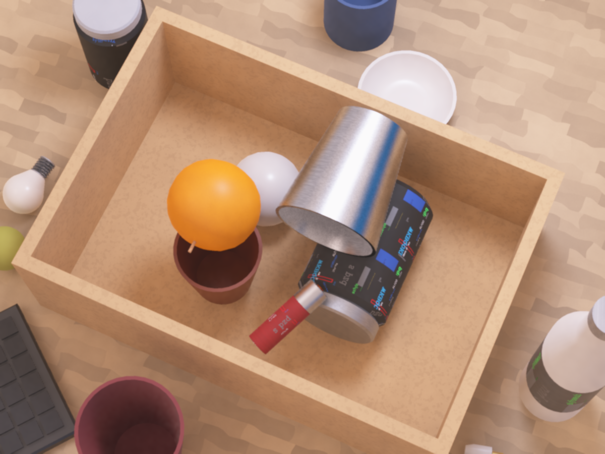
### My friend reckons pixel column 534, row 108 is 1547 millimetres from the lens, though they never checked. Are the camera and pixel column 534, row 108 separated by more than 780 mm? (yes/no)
Yes.

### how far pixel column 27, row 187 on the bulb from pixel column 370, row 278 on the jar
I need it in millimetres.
Approx. 324 mm.

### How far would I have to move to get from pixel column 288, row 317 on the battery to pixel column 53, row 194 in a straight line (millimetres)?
Approx. 219 mm.

